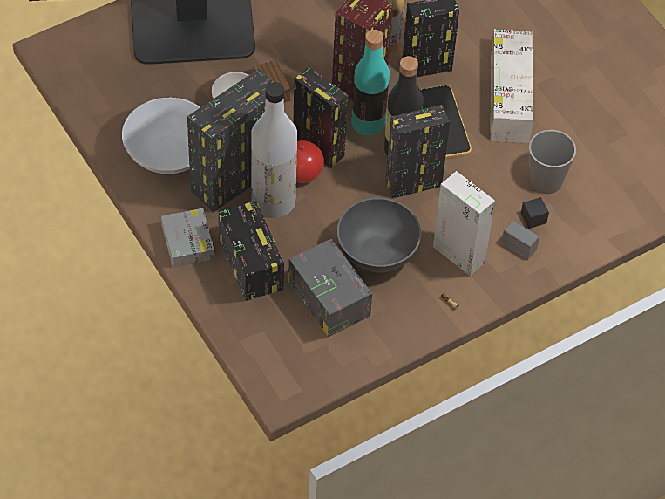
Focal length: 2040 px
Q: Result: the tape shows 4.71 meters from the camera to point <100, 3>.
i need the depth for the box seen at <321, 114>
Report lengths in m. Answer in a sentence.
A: The range from the camera to the box seen at <321, 114> is 3.46 meters.
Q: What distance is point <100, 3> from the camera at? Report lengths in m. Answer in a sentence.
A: The depth of point <100, 3> is 4.71 meters.
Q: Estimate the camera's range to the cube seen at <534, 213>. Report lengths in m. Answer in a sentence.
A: The cube seen at <534, 213> is at a depth of 3.47 meters.
